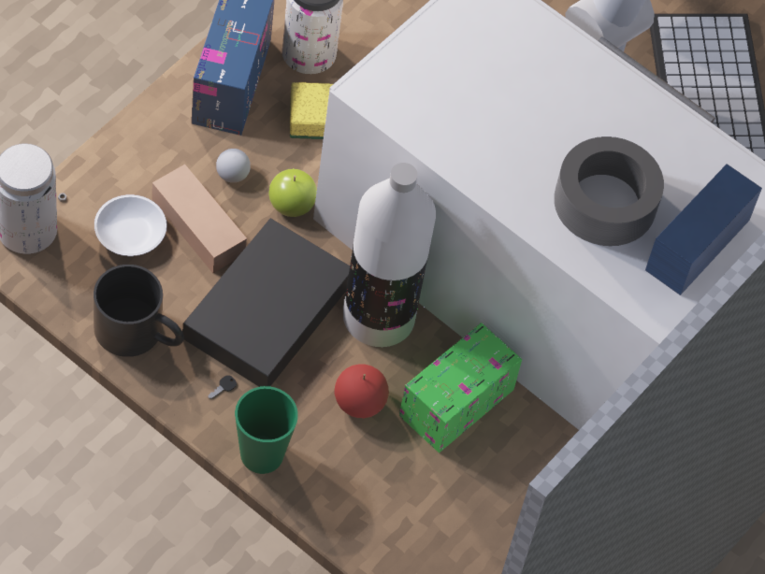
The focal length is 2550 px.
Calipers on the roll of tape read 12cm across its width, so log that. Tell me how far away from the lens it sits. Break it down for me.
Real size ≈ 12.0 cm, as given
Edges: (559, 174), (657, 207)
Apparent size = √((657 − 559)² + (207 − 174)²) = 103 px
Distance from the camera = focal length × real size ÷ apparent size = 2550 × 12.0 ÷ 103 = 297.1 cm
